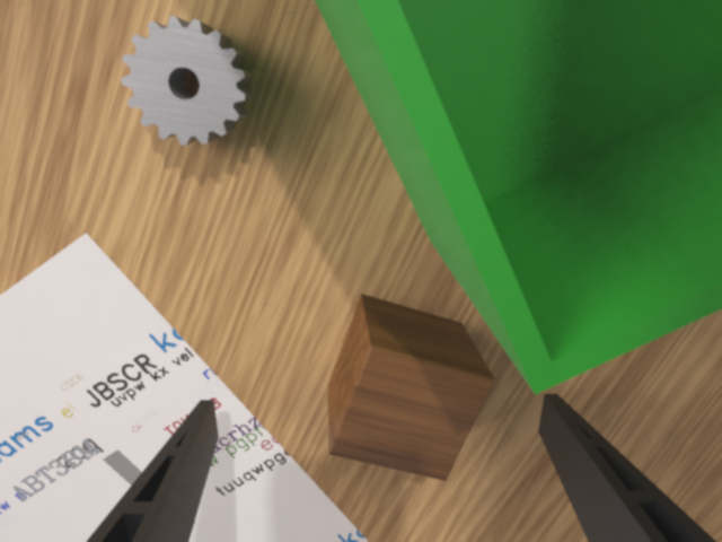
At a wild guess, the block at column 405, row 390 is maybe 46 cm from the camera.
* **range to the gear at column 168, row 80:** 13 cm
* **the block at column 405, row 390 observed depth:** 14 cm
